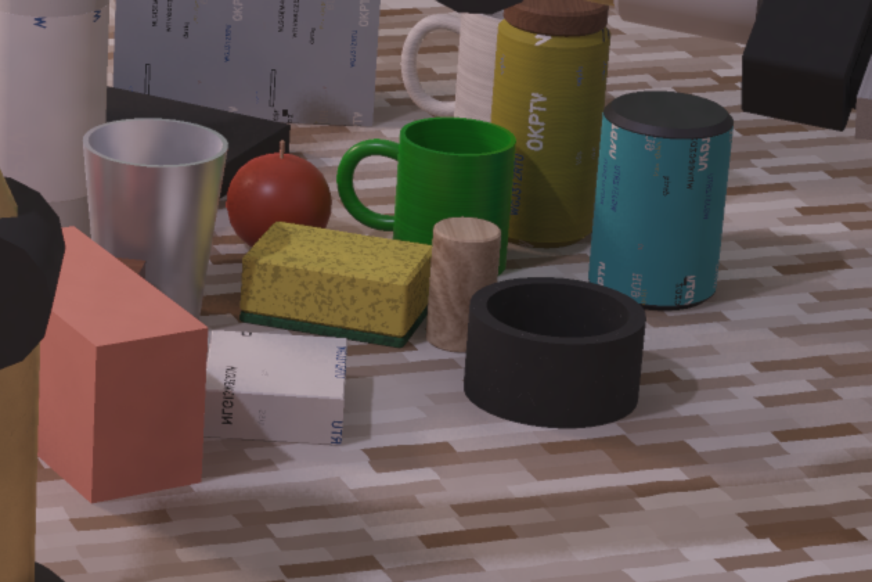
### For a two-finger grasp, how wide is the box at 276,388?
Roughly 7 cm.

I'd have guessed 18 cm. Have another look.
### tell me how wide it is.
Around 7 cm across.

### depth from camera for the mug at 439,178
I'd estimate 195 cm.

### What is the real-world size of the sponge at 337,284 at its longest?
I'd say 11 cm.

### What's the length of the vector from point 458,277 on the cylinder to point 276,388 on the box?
Roughly 16 cm.

